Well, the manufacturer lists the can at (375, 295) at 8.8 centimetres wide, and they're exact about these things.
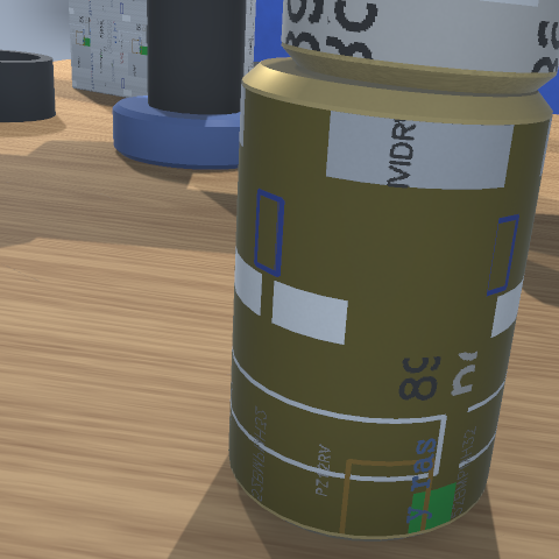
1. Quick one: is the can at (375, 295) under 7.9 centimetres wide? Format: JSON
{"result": false}
